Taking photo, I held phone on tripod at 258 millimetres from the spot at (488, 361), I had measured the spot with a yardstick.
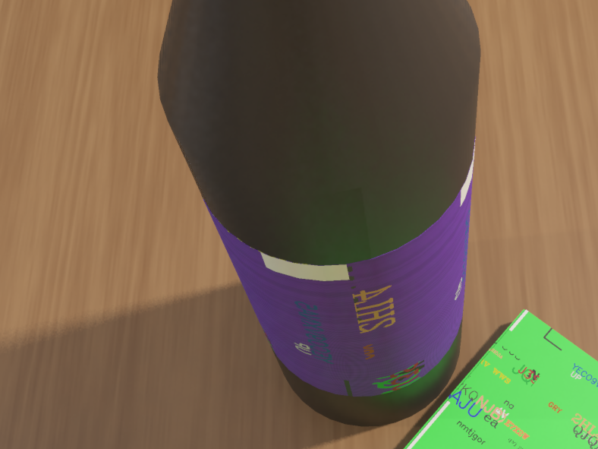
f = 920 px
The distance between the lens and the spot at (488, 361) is 258 millimetres.
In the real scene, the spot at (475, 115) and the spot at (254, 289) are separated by 63 millimetres, point to point.
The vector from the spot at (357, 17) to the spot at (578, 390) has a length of 159 millimetres.
